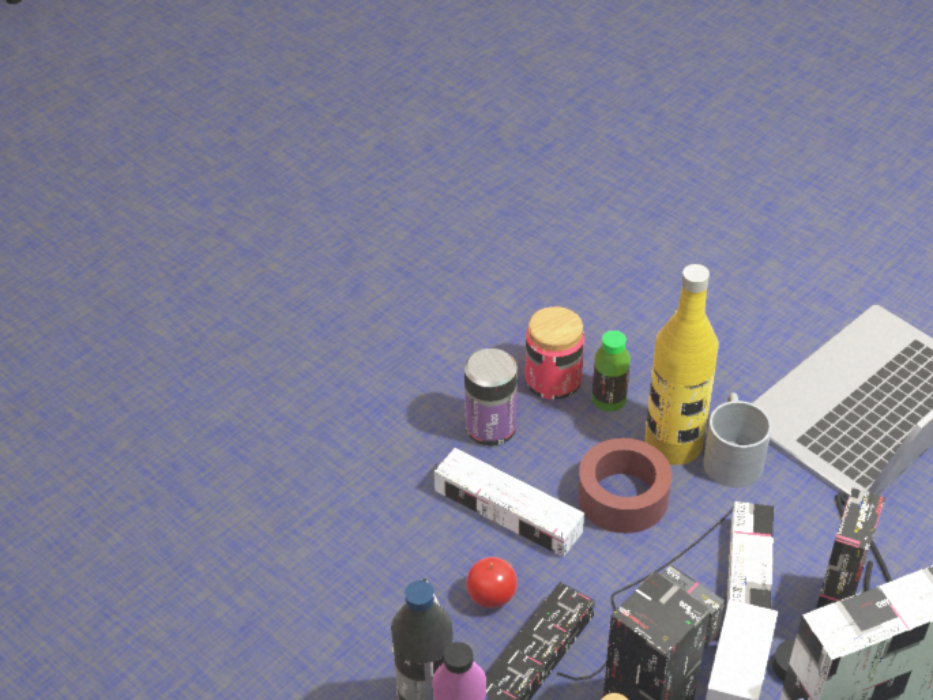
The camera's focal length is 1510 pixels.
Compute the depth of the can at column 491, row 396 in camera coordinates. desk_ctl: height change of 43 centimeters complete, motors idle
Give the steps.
Real size ~ 13.1 cm
Edges: (491, 349), (491, 446)
Apparent size = 446 - 349 = 97 px
Depth = focal length * real size / apparent size = 1510 * 13.1 / 97 = 203.9 cm
